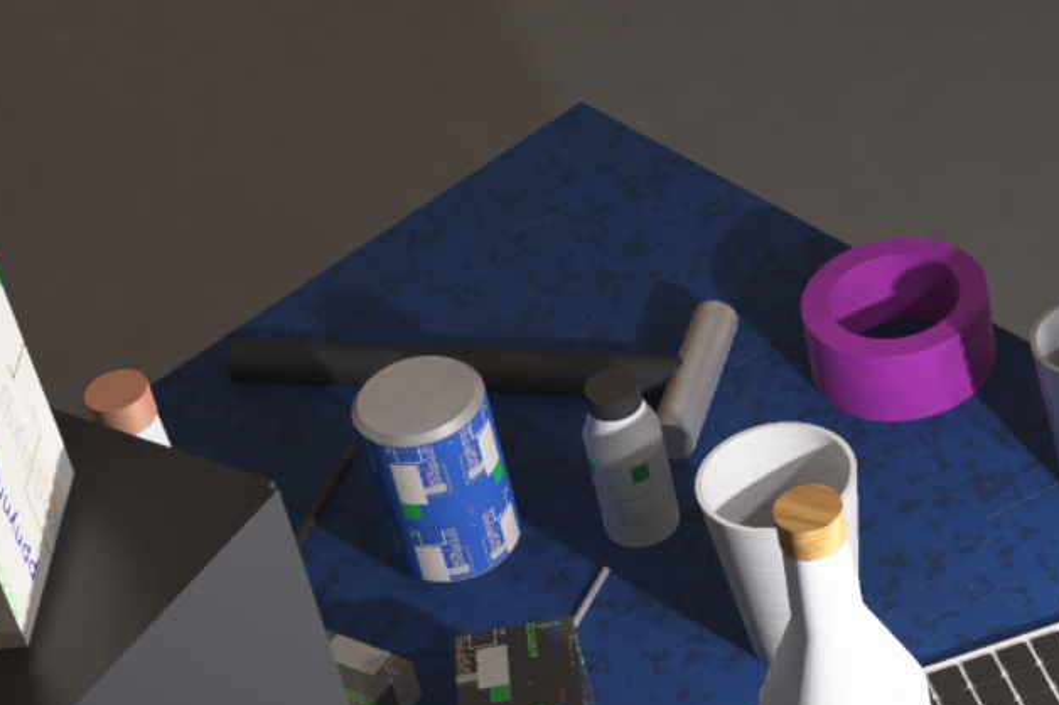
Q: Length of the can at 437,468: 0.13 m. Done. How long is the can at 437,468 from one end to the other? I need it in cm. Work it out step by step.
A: Physical size ~ 13.0 cm (as stated)
Answer: 13.0 cm
